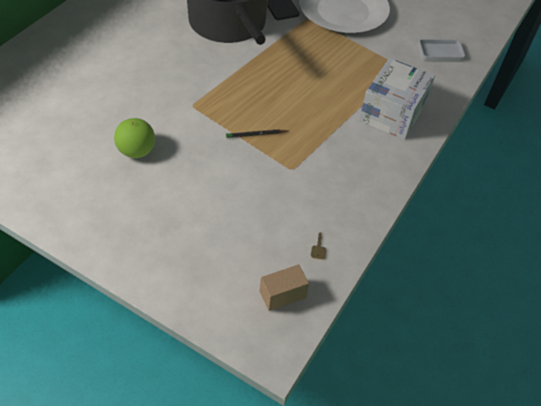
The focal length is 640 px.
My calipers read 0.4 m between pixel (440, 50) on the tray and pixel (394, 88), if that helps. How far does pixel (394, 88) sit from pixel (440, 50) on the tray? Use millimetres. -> 400 mm
